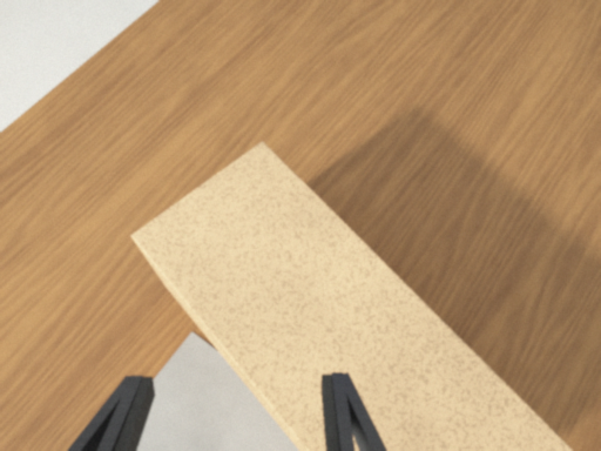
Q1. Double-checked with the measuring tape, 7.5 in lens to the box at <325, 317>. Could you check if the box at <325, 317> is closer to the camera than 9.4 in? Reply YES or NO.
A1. YES

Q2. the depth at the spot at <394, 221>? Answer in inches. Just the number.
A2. 11.3

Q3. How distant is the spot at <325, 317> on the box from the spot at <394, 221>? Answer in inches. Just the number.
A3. 4.4

